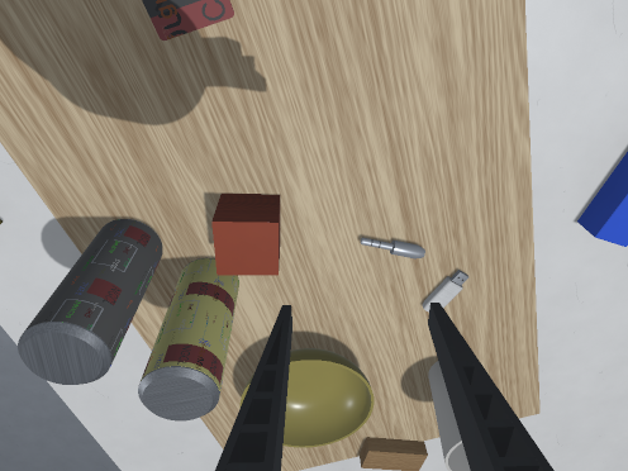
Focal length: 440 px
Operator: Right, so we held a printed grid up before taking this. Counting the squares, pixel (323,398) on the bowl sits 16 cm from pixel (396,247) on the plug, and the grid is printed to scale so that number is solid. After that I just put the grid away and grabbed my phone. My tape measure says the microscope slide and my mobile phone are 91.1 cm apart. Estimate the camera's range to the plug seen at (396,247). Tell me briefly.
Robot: 28.6 cm from the camera.
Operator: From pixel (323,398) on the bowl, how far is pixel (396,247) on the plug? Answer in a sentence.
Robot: It comes to 16 cm.
